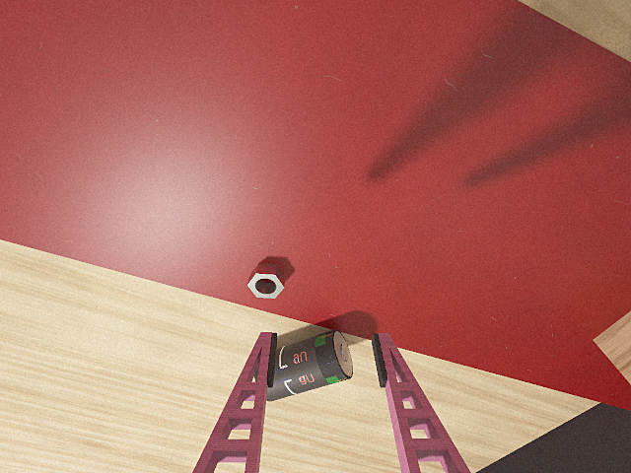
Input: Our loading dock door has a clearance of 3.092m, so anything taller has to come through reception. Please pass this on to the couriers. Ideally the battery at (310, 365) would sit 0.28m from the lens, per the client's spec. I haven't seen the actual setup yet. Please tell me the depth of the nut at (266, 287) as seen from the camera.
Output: 0.206m
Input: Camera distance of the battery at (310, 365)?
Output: 0.211m
